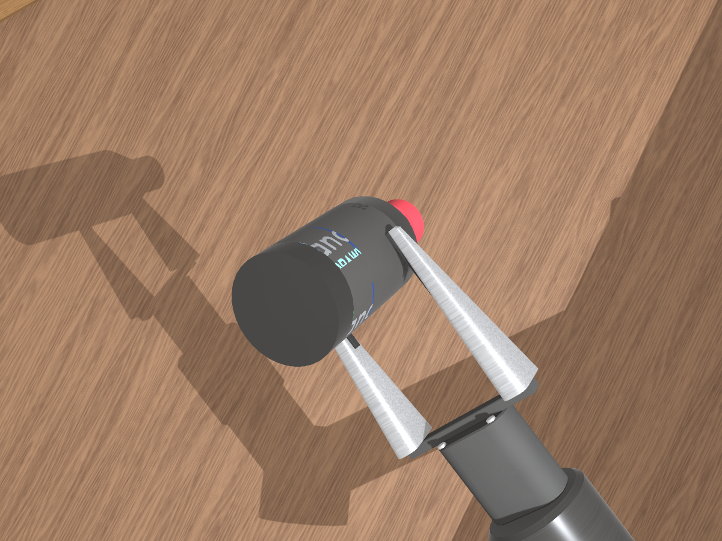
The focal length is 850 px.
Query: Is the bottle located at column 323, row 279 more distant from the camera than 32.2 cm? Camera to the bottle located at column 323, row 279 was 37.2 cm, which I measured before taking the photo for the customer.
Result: yep
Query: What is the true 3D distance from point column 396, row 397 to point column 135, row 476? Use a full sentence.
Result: The straight-line distance between point column 396, row 397 and point column 135, row 476 is 100 cm.
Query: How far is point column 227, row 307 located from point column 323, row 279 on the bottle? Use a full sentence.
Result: In the real scene, point column 323, row 279 on the bottle and point column 227, row 307 are separated by 102.2 cm, point to point.
